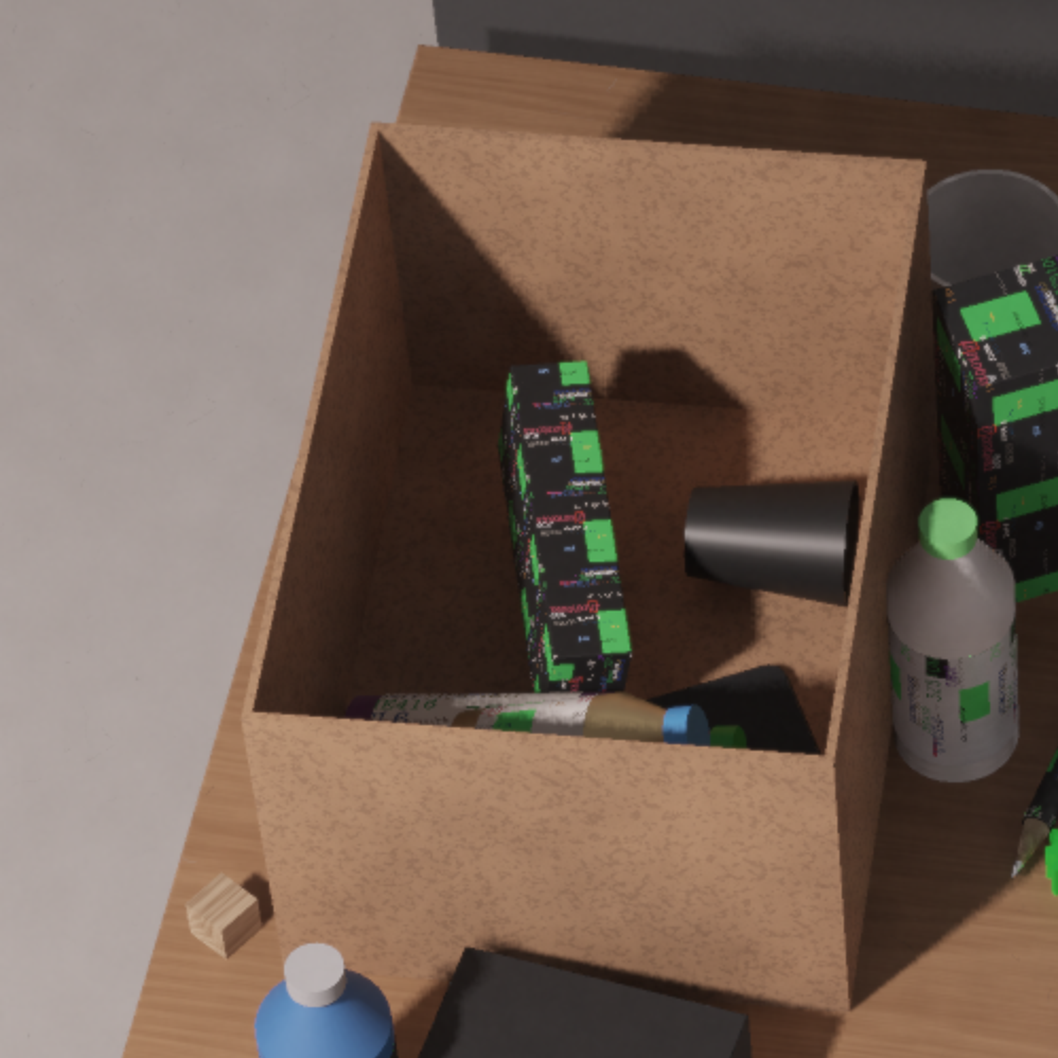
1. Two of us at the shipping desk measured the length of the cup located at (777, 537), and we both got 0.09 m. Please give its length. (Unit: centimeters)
9
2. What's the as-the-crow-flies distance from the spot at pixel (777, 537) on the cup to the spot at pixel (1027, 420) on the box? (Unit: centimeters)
16
